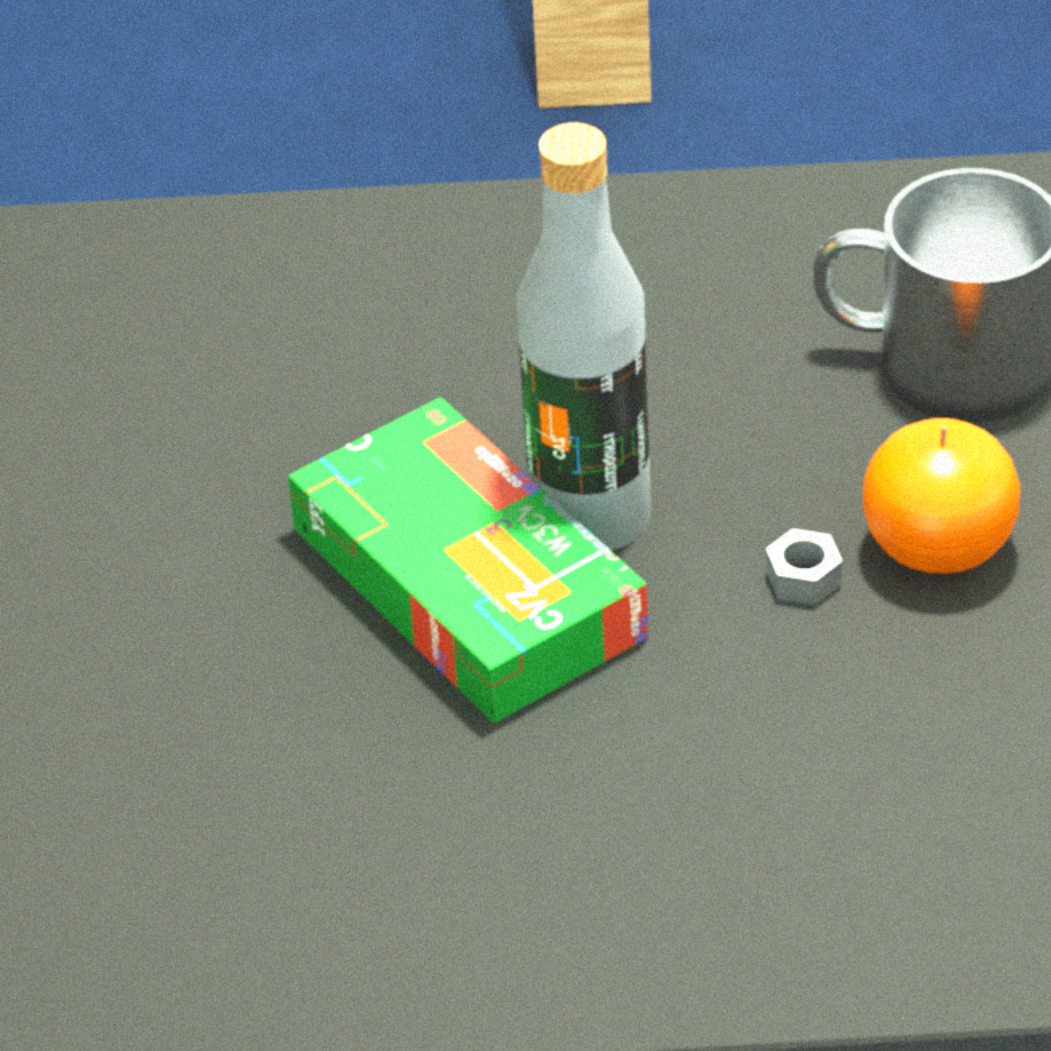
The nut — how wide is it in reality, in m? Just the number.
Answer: 0.04
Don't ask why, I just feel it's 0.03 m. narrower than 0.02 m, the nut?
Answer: no
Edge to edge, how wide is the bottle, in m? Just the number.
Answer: 0.06
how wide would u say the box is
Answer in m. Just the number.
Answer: 0.1
